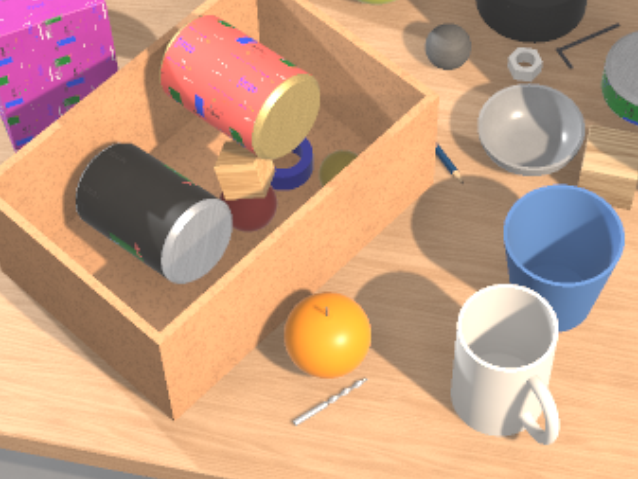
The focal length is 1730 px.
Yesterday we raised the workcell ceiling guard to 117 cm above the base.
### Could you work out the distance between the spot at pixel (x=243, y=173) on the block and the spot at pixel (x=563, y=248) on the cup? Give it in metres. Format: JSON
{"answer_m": 0.26}

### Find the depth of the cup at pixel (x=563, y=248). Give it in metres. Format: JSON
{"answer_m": 1.37}

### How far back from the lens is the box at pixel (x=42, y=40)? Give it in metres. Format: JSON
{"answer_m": 1.34}

